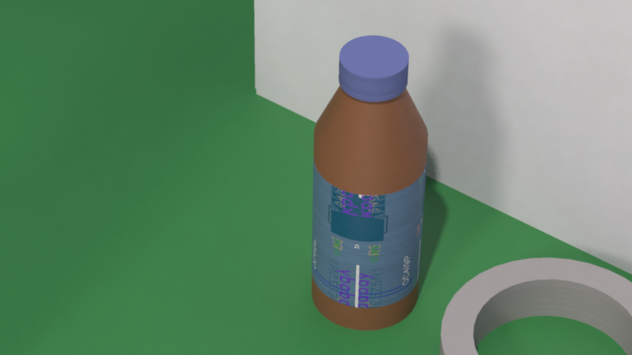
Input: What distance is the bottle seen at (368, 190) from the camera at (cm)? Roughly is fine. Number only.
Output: 86
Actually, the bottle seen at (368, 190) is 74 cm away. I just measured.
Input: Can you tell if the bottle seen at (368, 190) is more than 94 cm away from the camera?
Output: no
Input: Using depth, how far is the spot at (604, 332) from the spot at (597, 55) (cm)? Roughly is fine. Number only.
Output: 11
